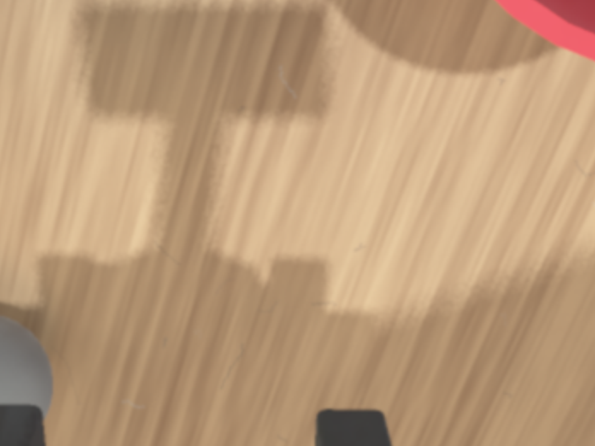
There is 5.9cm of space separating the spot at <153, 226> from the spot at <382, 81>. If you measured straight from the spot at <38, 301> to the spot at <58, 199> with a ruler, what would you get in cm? 2.6cm
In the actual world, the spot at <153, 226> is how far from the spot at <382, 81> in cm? 5.9cm
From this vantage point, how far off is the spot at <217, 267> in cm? 18cm
